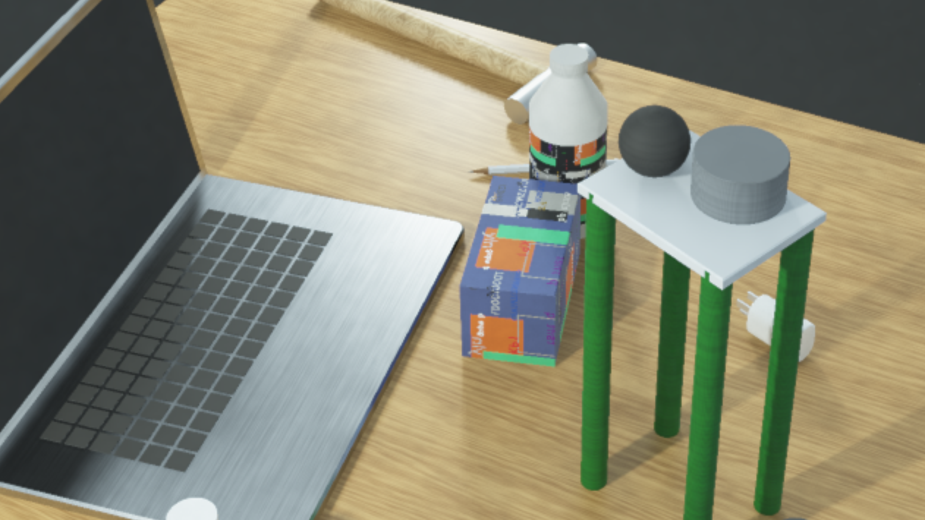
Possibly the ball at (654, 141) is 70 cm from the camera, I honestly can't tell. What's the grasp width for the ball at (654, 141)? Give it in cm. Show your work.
Distance: about 97.6 cm
Edges: (619, 141), (689, 141)
Apparent size = 689 - 619 = 70 px
Focal length: about 1640 px
Physical size = distance * apparent size / focal length = 97.6 * 70 / 1640 = 4.2 cm
